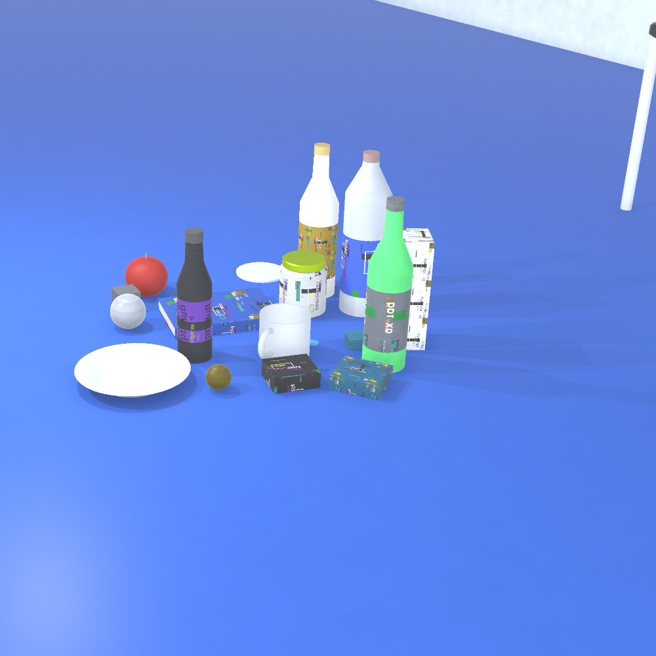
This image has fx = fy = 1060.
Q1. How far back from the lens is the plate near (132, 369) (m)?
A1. 1.77

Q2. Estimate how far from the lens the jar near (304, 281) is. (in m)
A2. 1.96

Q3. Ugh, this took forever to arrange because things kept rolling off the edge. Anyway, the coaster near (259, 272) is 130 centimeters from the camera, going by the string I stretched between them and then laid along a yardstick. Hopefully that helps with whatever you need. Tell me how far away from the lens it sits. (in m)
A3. 1.3

